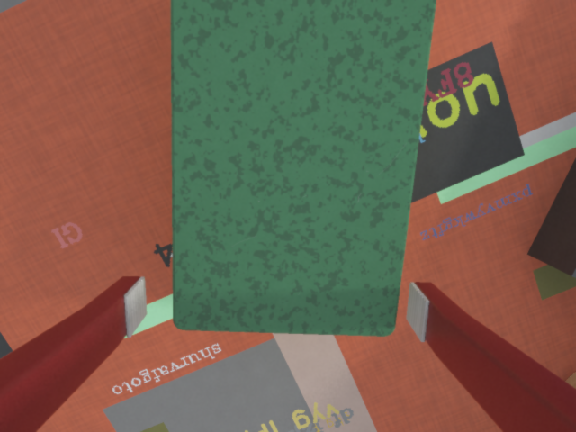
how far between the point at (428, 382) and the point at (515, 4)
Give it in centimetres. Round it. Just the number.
15

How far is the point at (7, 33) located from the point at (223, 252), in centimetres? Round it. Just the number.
11

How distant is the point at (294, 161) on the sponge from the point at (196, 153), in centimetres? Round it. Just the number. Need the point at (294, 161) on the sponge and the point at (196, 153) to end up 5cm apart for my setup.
3

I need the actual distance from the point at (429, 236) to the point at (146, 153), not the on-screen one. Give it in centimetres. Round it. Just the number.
11

